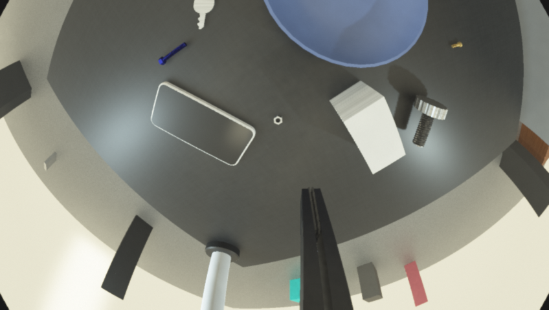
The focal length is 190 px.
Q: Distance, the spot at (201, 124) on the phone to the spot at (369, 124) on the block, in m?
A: roughly 0.196 metres
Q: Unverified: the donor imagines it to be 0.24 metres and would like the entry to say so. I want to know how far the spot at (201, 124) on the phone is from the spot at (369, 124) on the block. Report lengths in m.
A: Roughly 0.196 metres in a straight line.
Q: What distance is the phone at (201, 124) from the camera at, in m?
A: The camera is 0.23 metres from the phone at (201, 124).
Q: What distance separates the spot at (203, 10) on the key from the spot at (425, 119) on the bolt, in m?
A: It's about 0.294 metres.
